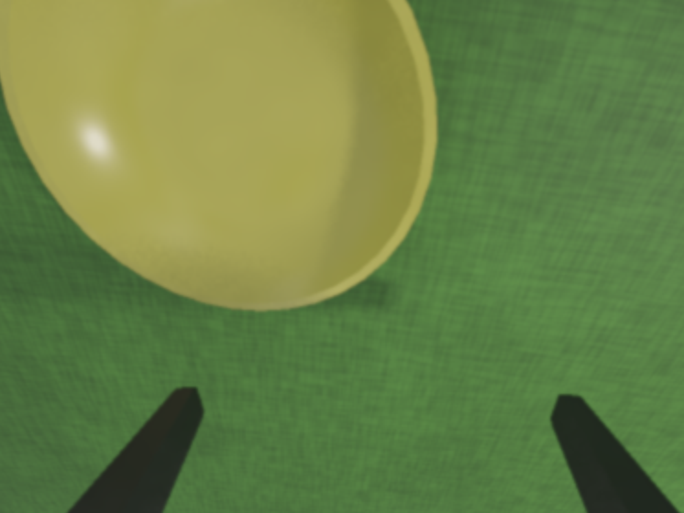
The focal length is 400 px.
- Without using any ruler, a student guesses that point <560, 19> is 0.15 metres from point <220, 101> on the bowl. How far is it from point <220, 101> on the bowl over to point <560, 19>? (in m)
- 0.099 metres
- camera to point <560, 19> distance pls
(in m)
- 0.109 metres
